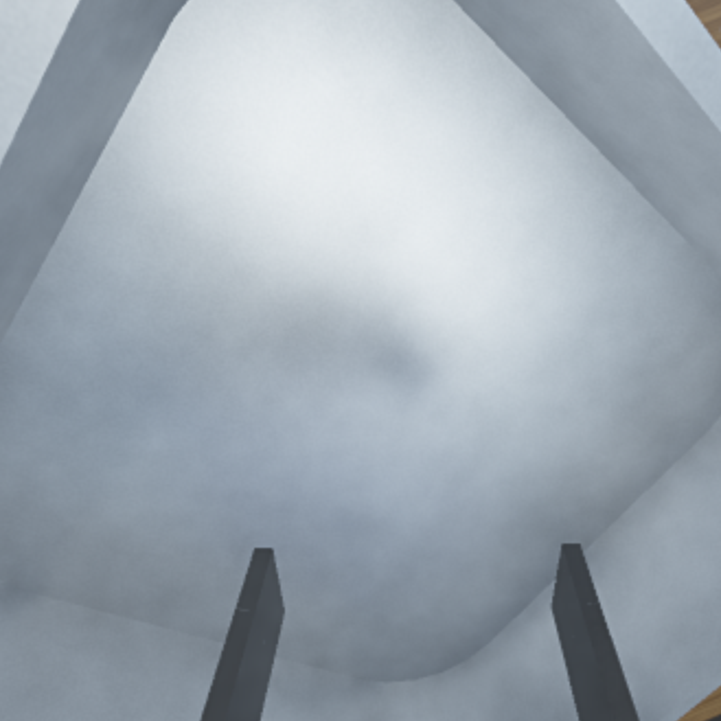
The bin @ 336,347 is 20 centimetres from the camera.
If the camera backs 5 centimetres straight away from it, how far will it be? 25 centimetres.
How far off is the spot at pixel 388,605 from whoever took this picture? About 26.6 centimetres.
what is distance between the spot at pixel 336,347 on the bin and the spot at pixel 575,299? About 8.9 centimetres.
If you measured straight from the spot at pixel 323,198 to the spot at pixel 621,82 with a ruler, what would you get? About 9 centimetres.
